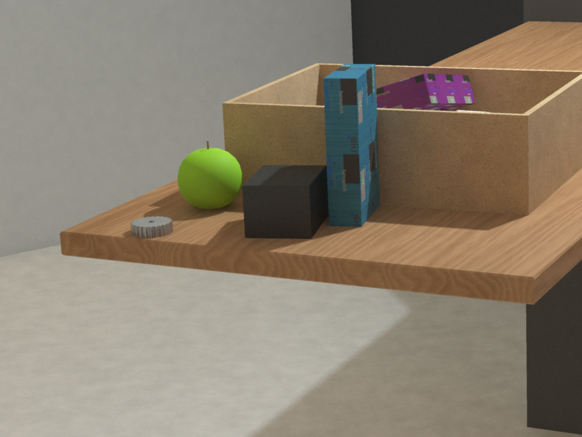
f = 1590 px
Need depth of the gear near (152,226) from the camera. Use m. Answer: About 1.9 m
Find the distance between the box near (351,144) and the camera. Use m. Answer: About 1.8 m
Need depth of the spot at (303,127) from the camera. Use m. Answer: About 2 m
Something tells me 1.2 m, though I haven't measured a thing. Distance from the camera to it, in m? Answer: About 2 m
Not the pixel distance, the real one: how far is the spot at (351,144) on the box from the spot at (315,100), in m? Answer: About 0.4 m
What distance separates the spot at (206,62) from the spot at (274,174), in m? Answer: About 3.7 m
